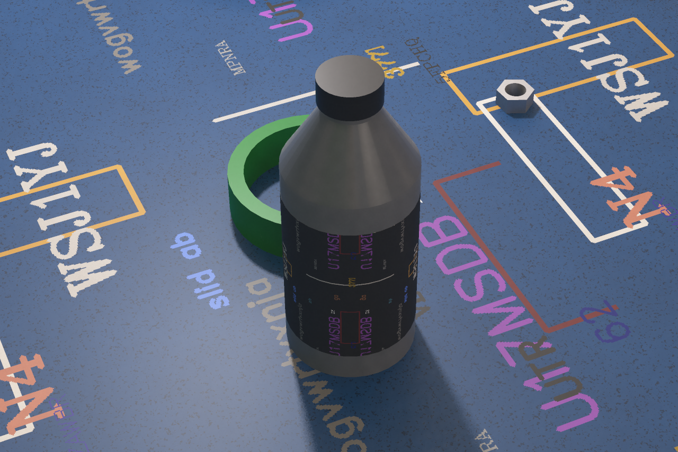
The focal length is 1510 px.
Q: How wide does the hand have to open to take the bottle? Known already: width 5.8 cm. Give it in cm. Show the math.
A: Real size = 5.8 cm (from the question)
Answer: 5.8 cm
